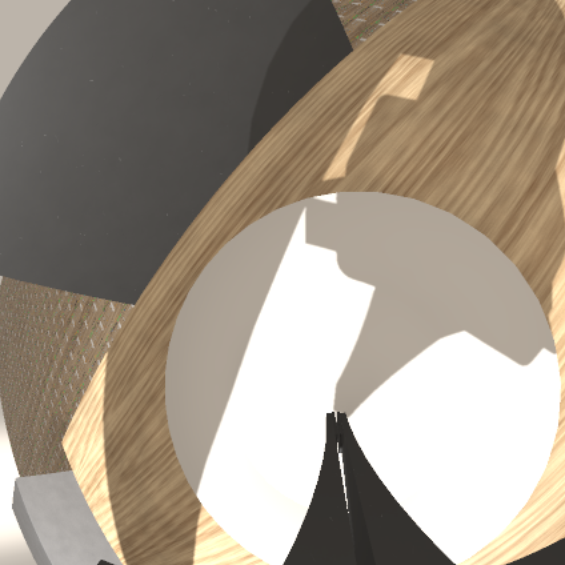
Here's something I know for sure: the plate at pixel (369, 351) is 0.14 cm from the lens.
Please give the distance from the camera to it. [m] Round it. Roughly 0.14 m. The 0.14 cm figure must have the wrong number or unit.
